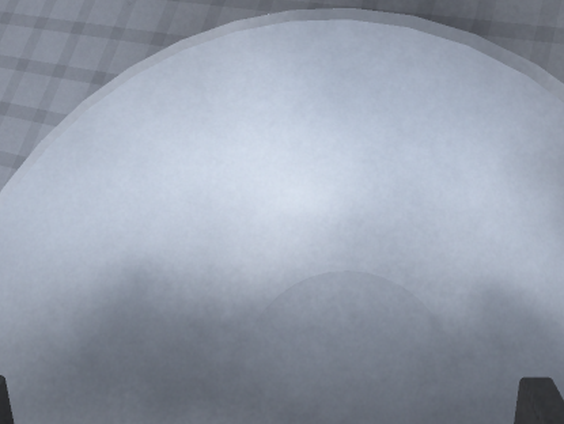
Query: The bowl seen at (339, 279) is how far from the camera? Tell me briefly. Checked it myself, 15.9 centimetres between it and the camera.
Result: 15.9 centimetres from the camera.
